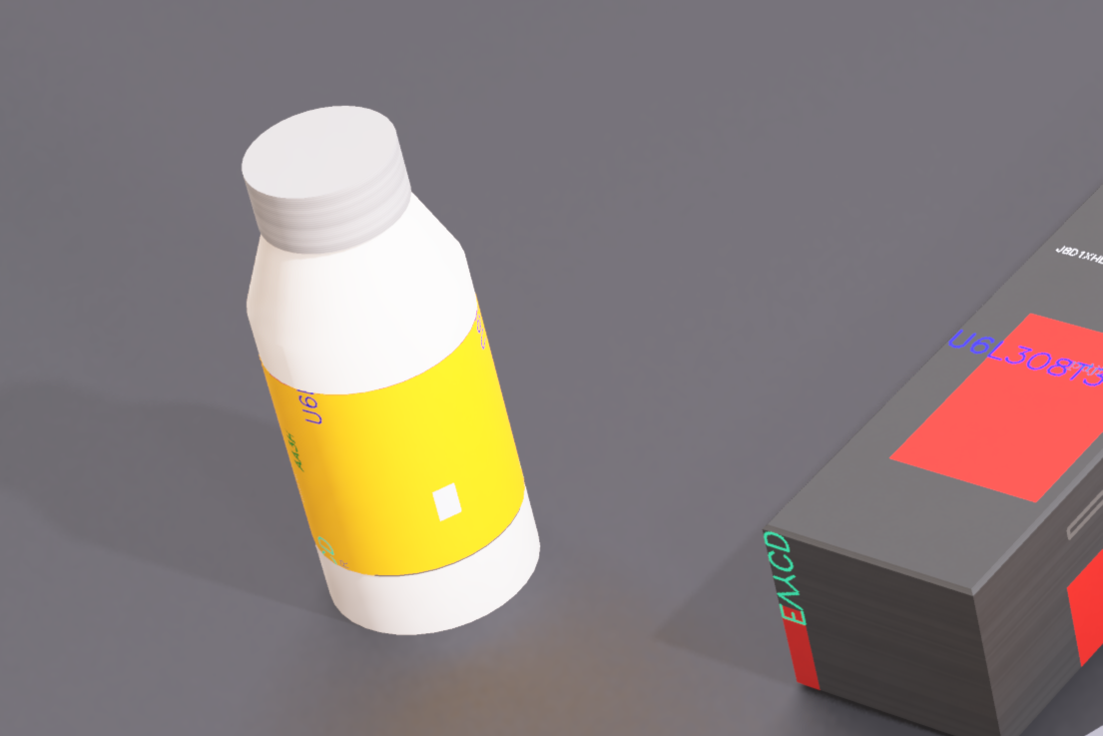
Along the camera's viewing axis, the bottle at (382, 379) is 93.6 cm out.
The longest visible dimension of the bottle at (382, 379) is 10.8 cm.
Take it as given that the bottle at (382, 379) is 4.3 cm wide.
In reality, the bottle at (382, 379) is 4.3 cm wide.
